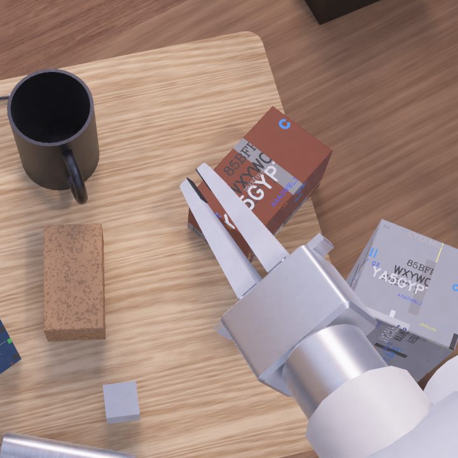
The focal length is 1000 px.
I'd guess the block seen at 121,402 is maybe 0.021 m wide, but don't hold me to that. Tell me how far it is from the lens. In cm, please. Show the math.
Actual span: about 2.7 cm
Edges: (105, 404), (137, 400)
Apparent span = sqrt((137 - 105)^2 + (404 - 400)^2) = 32 px
Distance from the camera = focal length * actual span / apparent span = 1000 * 2.7 / 32 = 84.4 cm
